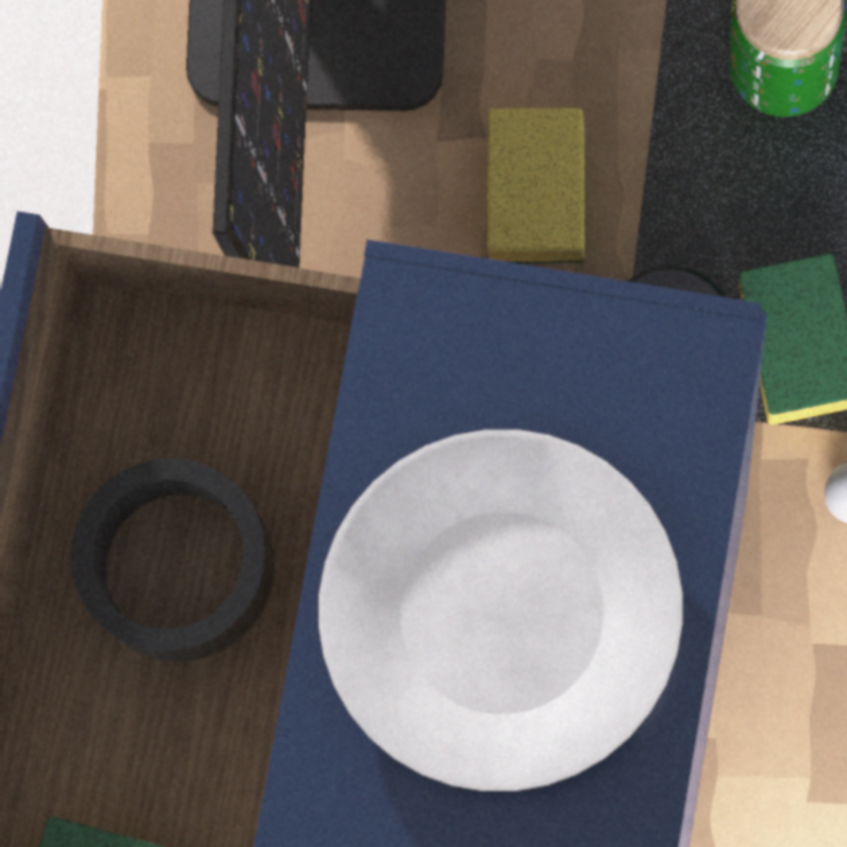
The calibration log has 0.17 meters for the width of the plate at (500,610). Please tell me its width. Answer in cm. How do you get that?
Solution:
Physical size ≈ 17.0 cm (your figure)
There's nothing to calculate: the width is 17.0 cm.
